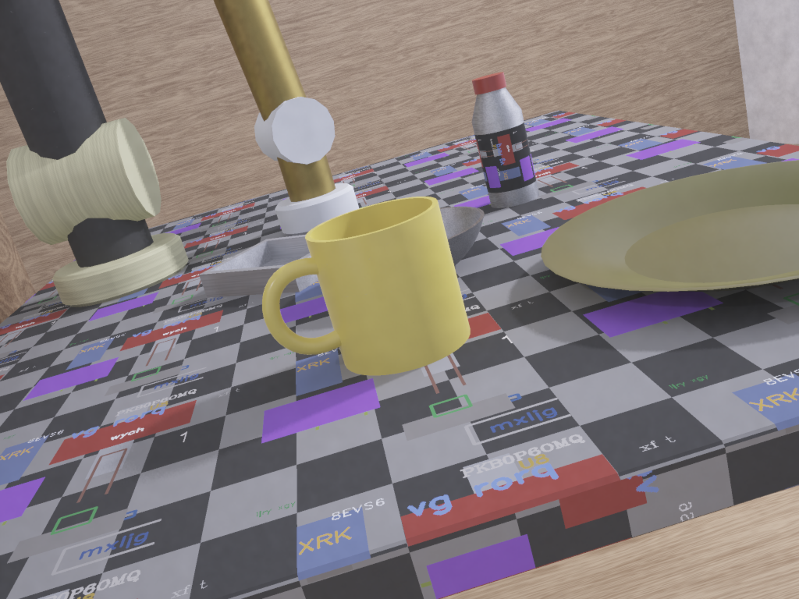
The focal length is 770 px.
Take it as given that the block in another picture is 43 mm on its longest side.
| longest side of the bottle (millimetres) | 121 |
